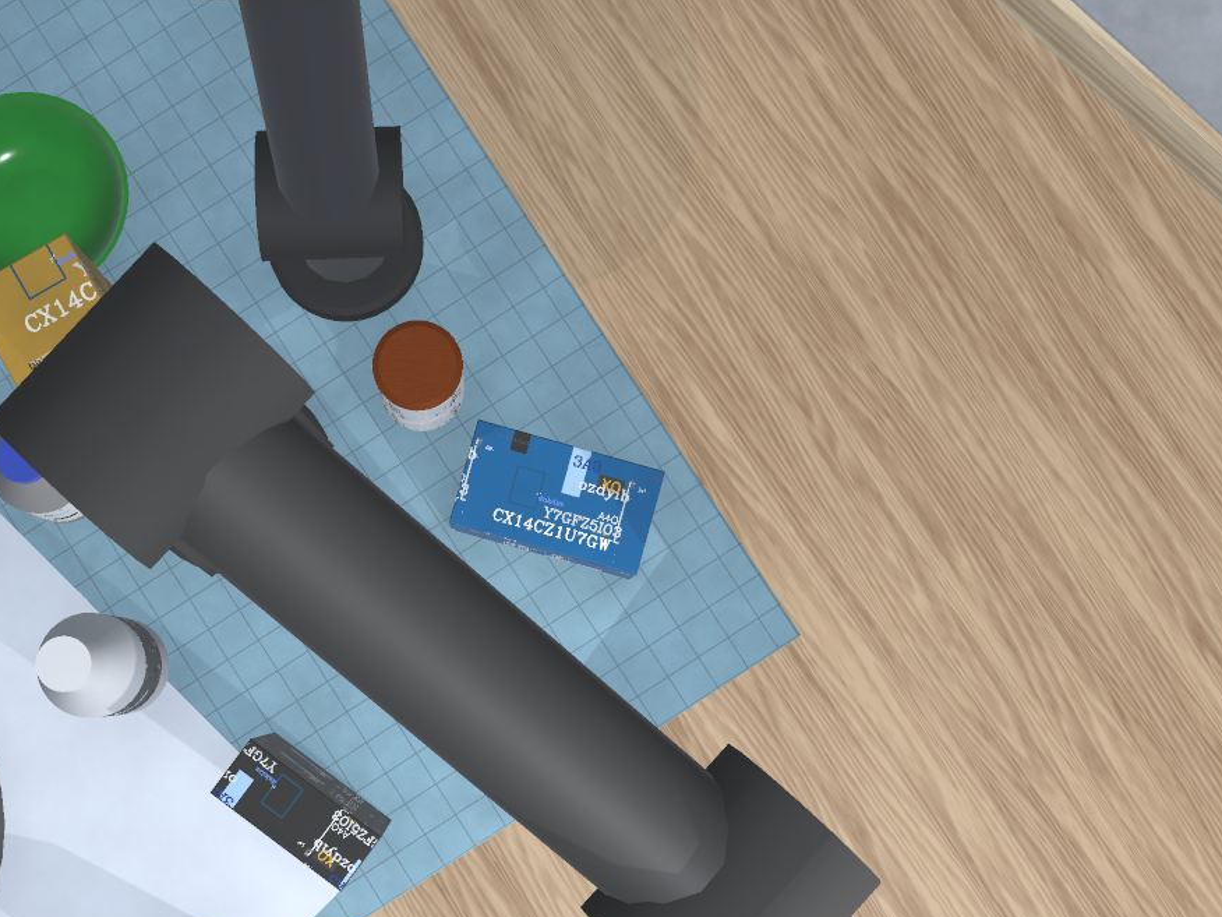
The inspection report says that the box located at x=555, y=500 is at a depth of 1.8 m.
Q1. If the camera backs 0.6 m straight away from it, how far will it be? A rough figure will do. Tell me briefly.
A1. That would be 2.4 m.

